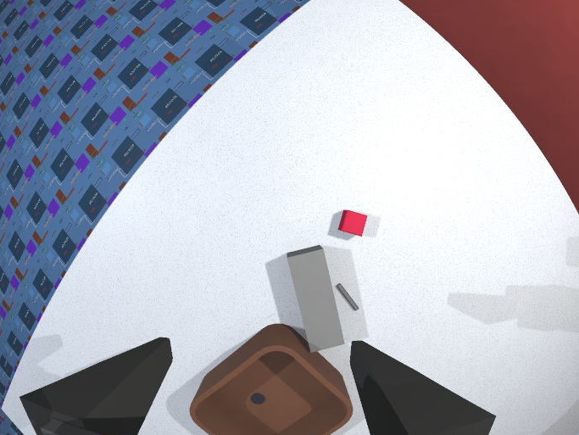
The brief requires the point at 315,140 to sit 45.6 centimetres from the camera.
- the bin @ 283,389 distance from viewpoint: 36.7 centimetres
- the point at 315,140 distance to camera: 36.5 centimetres
